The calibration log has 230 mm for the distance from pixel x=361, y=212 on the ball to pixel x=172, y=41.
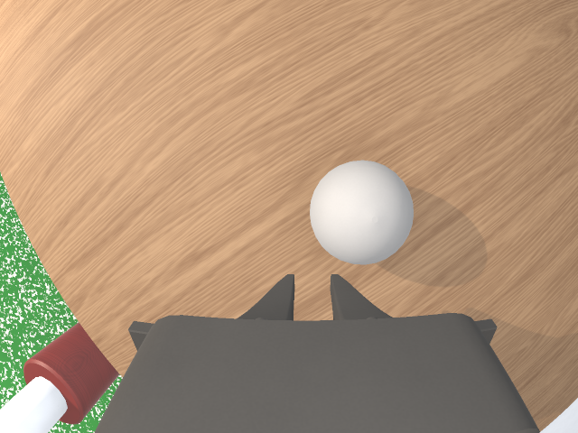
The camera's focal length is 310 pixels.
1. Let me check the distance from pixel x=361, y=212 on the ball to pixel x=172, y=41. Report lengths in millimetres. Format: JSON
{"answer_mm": 230}
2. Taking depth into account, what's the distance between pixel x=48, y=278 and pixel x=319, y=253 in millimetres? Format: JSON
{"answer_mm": 665}
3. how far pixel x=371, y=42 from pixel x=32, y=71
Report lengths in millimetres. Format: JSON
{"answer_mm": 378}
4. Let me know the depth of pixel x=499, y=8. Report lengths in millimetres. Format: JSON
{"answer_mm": 224}
